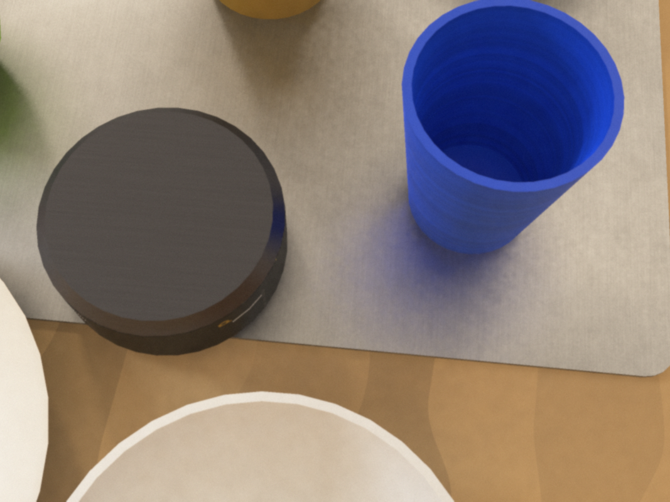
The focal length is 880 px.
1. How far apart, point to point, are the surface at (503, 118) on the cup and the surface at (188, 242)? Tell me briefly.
Estimated: 0.124 m.
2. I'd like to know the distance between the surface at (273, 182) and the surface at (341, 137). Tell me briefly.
Roughly 0.055 m.
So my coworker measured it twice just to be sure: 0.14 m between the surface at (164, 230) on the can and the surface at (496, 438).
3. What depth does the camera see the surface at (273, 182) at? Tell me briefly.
Depth: 0.311 m.
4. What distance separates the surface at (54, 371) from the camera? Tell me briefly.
It's 0.322 m away.
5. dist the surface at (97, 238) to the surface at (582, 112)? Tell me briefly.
0.17 m
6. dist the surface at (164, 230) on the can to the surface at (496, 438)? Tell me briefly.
0.14 m
